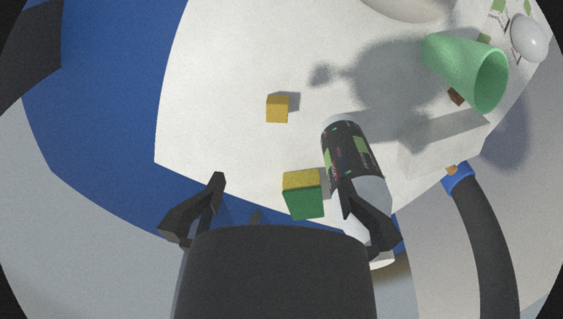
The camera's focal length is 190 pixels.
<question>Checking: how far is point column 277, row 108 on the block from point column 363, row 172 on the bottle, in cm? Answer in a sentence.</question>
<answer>A straight line from point column 277, row 108 on the block to point column 363, row 172 on the bottle would be 10.6 centimetres long.</answer>
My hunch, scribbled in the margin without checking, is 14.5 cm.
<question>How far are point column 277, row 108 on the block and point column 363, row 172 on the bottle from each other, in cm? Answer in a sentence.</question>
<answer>As the crow flies, point column 277, row 108 on the block to point column 363, row 172 on the bottle is 10.6 centimetres.</answer>
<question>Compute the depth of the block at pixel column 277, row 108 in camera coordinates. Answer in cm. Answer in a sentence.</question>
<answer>The distance from the camera to the block at pixel column 277, row 108 is 18.8 centimetres.</answer>
